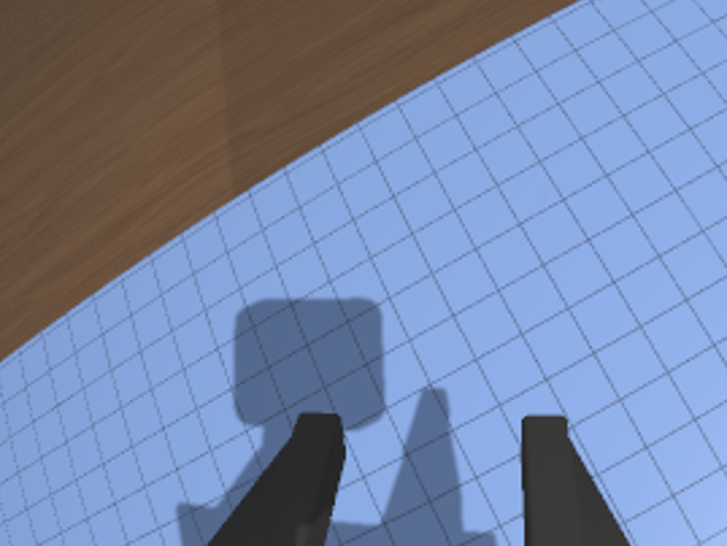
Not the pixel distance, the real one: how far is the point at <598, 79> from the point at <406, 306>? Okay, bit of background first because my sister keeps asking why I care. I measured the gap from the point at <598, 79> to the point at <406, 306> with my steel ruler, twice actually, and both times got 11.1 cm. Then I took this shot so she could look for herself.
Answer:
11.1 cm.
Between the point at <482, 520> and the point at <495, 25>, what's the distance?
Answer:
121.7 cm.
